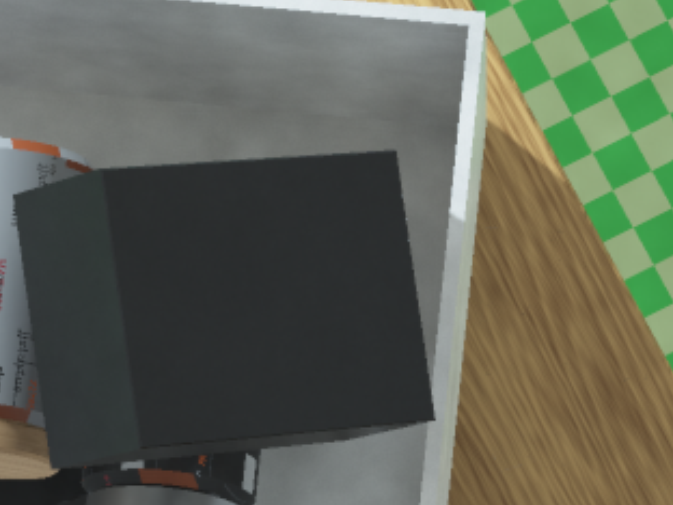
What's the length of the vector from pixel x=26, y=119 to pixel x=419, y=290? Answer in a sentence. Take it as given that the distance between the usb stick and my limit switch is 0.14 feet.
The distance from pixel x=26, y=119 to pixel x=419, y=290 is 0.7 feet.

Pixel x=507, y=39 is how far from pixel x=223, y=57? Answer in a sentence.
From pixel x=223, y=57 to pixel x=507, y=39 it is 2.7 feet.

